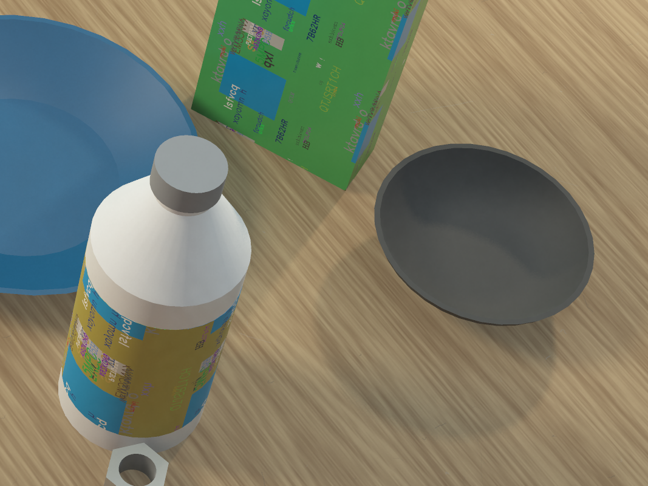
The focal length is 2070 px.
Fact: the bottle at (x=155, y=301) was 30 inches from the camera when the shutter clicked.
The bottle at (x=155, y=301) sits 30 inches from the camera.
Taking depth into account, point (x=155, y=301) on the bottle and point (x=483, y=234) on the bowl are 9 inches apart.
